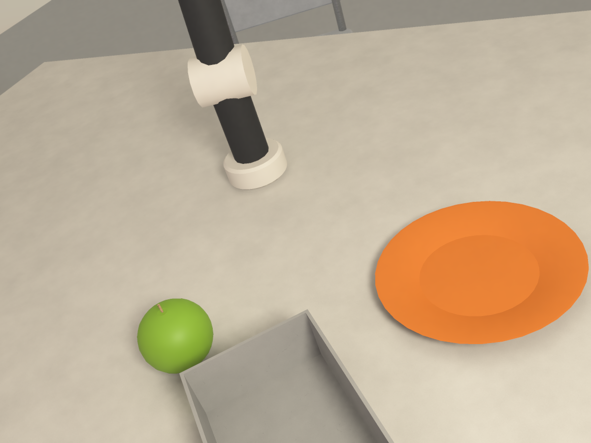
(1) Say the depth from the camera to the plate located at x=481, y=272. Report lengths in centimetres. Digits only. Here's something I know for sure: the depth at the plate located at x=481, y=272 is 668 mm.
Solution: 66.8
